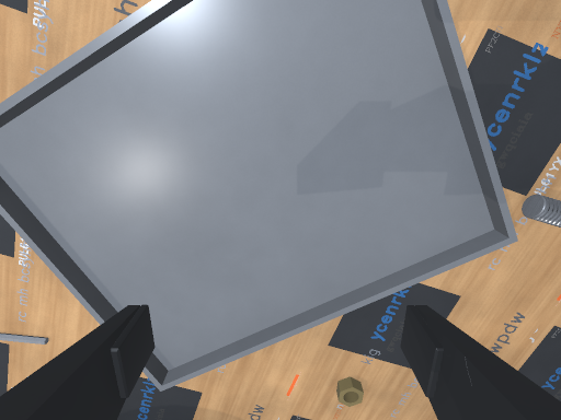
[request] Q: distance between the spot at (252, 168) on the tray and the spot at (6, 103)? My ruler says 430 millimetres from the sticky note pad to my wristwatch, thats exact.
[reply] 137 millimetres
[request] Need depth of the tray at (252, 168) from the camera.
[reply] 188 millimetres
